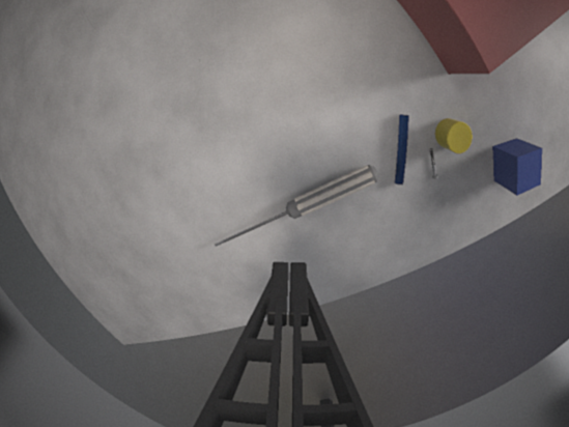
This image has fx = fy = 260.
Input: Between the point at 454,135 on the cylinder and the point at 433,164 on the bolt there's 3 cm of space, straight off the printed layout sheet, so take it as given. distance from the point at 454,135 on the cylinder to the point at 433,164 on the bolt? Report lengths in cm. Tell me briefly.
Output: Based on your figure, 3 cm.
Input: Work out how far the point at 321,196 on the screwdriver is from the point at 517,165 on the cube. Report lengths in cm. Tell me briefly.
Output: Straight line: 15 cm.
